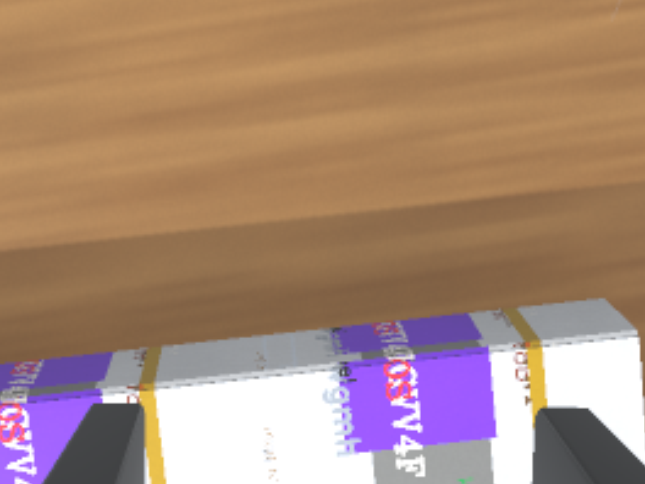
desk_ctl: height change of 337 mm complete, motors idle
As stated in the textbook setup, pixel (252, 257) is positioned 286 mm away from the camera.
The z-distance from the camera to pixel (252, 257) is 286 mm.
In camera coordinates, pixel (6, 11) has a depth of 270 mm.
